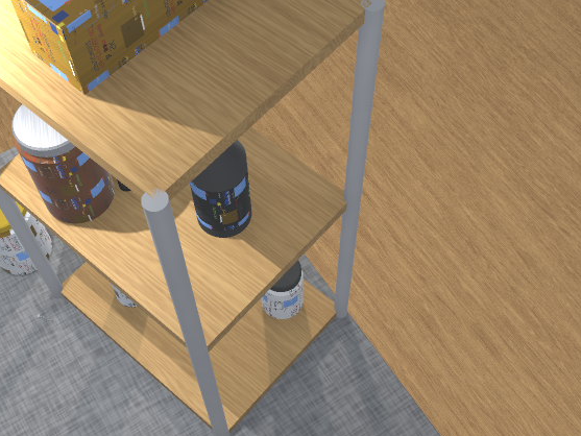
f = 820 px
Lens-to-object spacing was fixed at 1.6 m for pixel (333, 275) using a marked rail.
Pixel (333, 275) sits 1.6 m from the camera.
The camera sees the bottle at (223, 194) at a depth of 0.6 m.
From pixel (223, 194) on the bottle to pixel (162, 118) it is 0.16 m.
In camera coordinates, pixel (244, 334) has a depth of 0.84 m.
